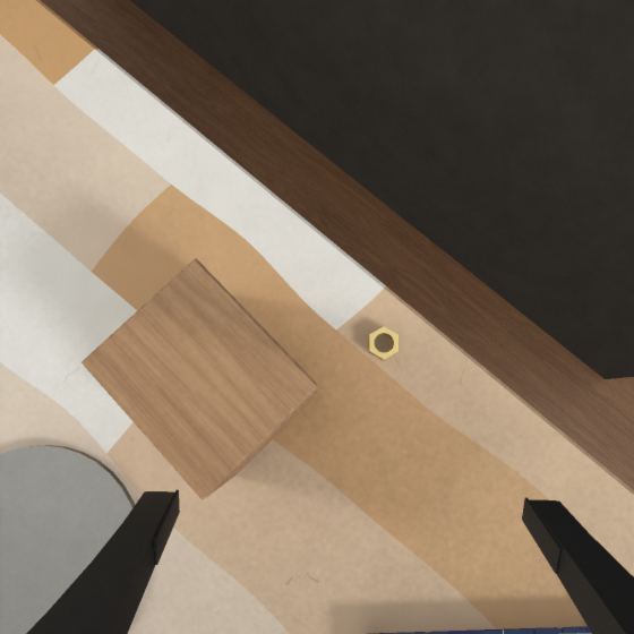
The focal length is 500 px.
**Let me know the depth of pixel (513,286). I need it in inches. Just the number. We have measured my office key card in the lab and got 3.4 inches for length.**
39.4

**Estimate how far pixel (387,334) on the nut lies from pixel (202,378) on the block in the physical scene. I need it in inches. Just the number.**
3.6

